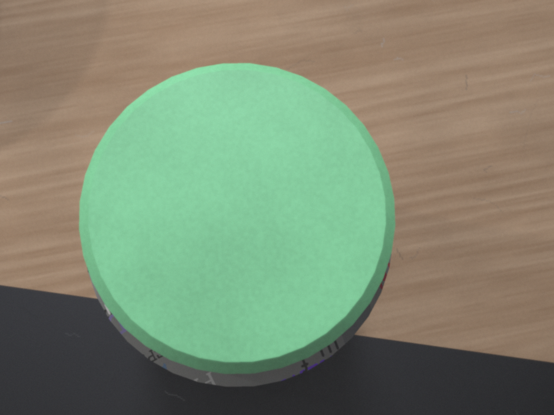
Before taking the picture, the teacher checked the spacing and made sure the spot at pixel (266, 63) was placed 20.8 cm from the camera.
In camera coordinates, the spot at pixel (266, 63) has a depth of 20.8 cm.
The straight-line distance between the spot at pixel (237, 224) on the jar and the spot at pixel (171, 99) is 1.9 cm.
